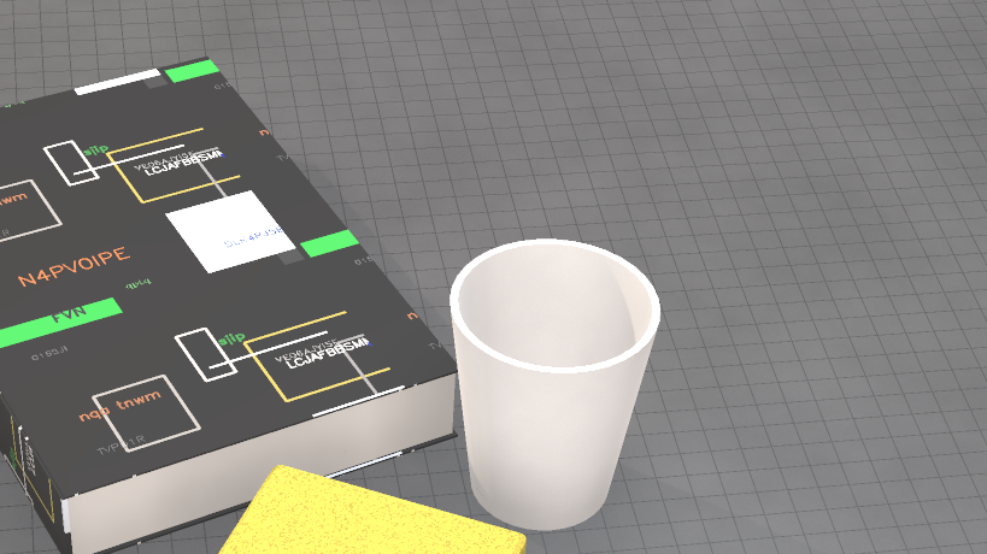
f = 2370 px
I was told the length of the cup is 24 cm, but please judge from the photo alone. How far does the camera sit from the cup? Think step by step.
Actual size ≈ 11.0 cm
Edge pixels: (547, 240), (579, 523)
Size in pixels = sqrt((579 - 547)^2 + (523 - 240)^2) = 285 px
Depth = focal length * actual size / size in pixels = 2370 * 11.0 / 285 = 91.5 cm
